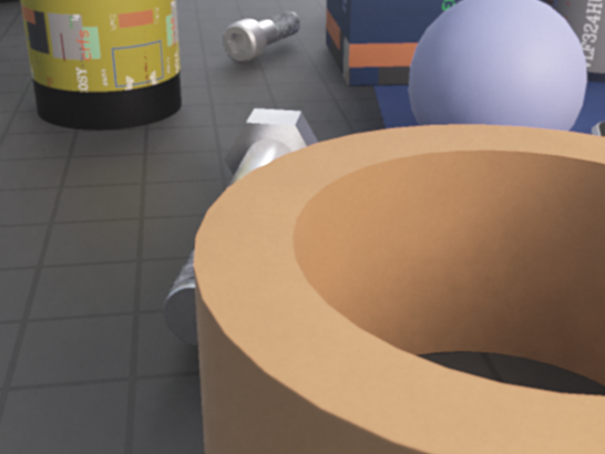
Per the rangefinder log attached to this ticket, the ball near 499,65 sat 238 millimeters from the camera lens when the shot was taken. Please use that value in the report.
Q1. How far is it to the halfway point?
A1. That comes to 119 millimeters.

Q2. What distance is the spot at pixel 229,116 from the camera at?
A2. The camera is 319 millimeters from the spot at pixel 229,116.

